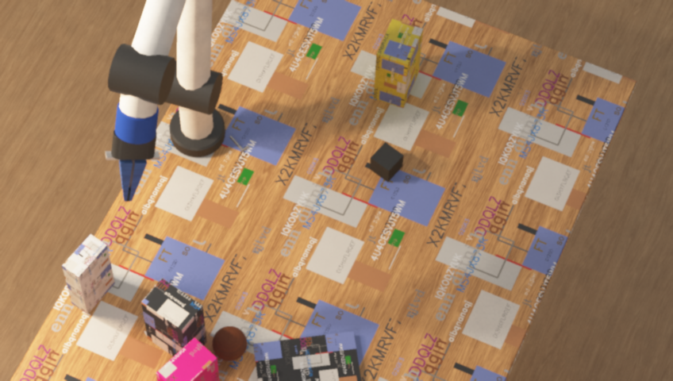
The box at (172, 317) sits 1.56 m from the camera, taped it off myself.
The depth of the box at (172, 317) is 1.56 m.
